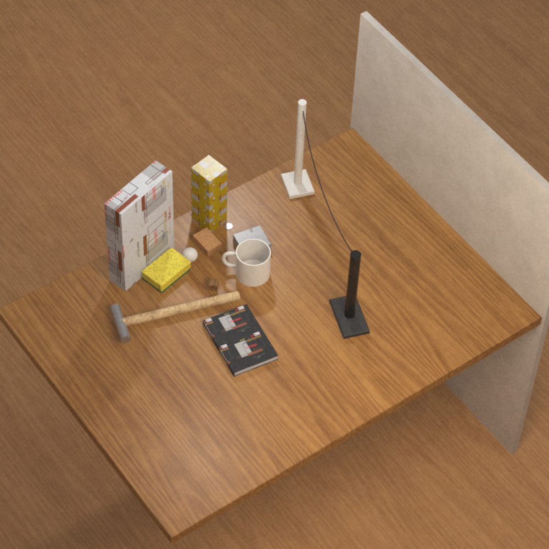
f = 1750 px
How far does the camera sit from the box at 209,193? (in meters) 4.59m.
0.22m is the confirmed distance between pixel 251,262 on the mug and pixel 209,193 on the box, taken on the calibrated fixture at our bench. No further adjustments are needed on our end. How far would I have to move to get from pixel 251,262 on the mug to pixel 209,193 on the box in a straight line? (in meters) 0.22m.
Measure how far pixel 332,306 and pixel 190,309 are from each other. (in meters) 0.37m.
